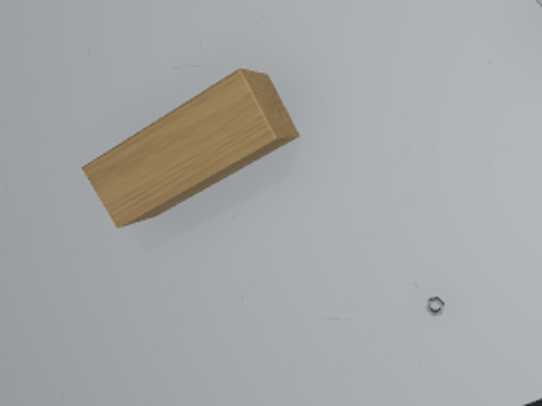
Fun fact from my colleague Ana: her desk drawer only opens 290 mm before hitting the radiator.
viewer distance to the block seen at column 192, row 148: 269 mm.
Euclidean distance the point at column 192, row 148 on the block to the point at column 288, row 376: 158 mm.
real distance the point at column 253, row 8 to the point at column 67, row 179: 166 mm.
